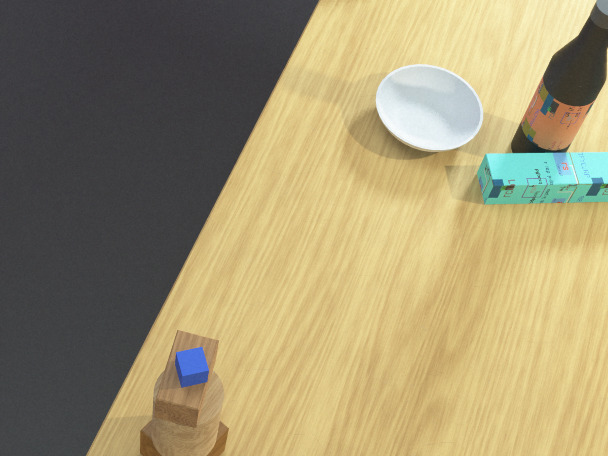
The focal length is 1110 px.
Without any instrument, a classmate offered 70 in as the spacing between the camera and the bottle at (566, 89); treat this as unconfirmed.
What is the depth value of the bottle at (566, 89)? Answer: 44.4 in
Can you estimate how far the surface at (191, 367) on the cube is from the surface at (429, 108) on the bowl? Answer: 21.1 in
